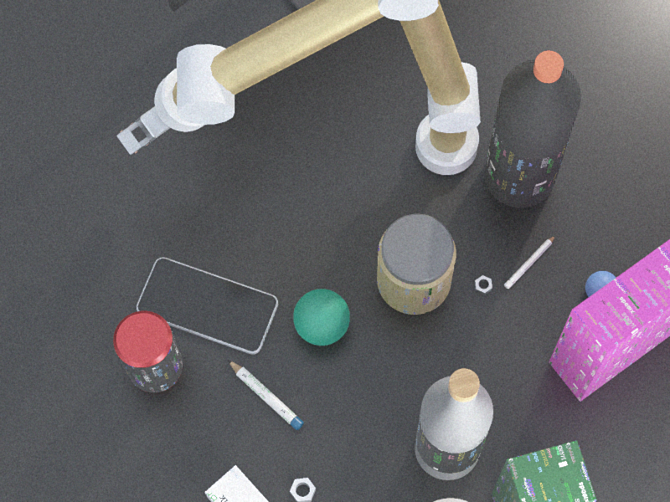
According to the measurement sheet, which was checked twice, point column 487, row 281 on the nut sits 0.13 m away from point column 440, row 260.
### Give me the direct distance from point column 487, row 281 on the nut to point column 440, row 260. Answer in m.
0.13 m

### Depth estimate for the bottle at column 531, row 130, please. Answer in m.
around 1.69 m

